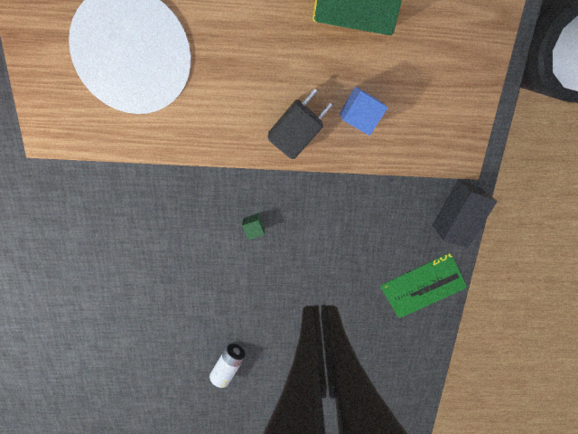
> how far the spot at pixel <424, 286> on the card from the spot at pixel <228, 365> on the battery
24.7 cm
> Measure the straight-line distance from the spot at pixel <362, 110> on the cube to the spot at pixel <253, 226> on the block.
15.6 cm
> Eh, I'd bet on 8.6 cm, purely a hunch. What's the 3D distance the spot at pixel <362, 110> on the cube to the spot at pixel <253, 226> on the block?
15.6 cm
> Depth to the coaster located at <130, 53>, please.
37.5 cm
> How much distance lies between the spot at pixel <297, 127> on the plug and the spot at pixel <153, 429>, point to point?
46.7 cm
